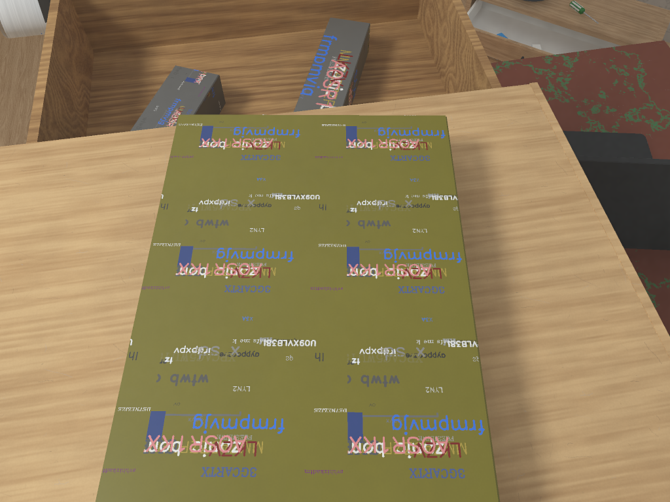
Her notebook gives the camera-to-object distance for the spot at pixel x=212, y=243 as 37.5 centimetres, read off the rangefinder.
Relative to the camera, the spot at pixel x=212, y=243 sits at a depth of 37.5 centimetres.
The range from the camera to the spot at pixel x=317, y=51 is 68 centimetres.
